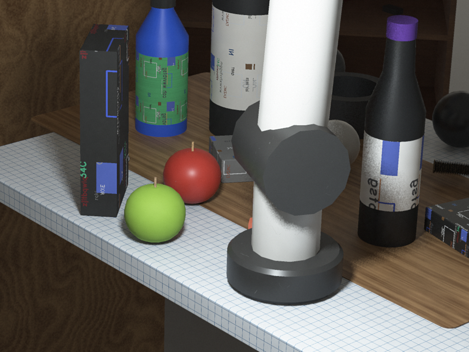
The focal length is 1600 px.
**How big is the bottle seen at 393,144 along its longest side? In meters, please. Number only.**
0.24

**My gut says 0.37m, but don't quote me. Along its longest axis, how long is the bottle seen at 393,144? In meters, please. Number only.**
0.24

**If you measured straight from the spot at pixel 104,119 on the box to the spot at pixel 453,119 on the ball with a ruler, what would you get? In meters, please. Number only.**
0.44

